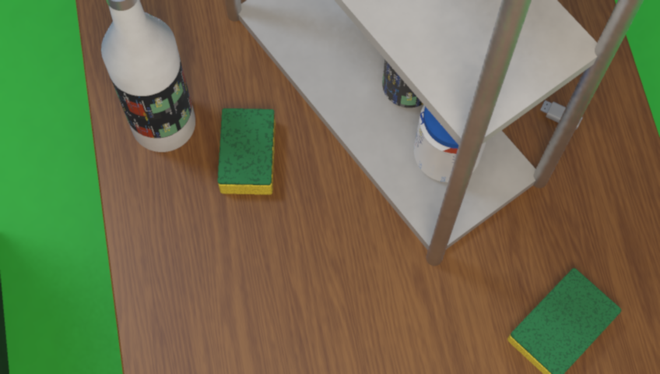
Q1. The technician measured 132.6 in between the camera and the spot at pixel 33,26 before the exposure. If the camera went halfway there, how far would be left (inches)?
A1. 66.3 in.

